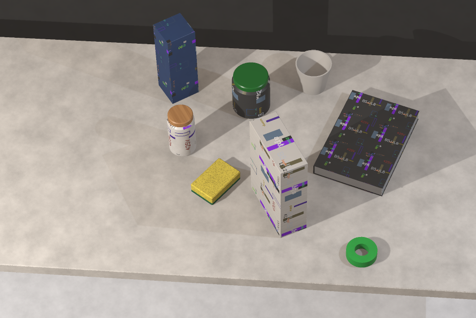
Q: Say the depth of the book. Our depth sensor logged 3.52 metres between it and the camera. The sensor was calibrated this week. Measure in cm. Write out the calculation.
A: Depth = 352.0 cm, as given
There's nothing to calculate: the depth is 352.0 cm.
